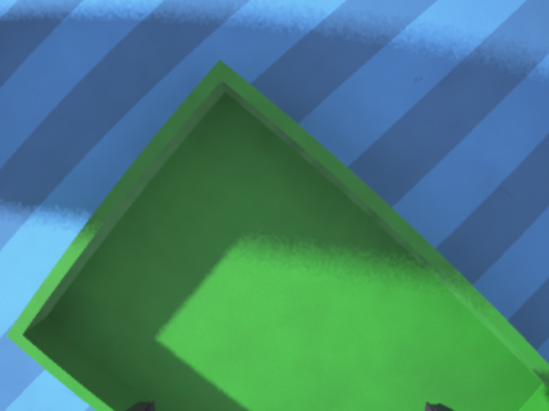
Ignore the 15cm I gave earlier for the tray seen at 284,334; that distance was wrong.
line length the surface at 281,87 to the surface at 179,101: 4cm
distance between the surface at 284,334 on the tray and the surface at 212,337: 3cm
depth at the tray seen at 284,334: 20cm
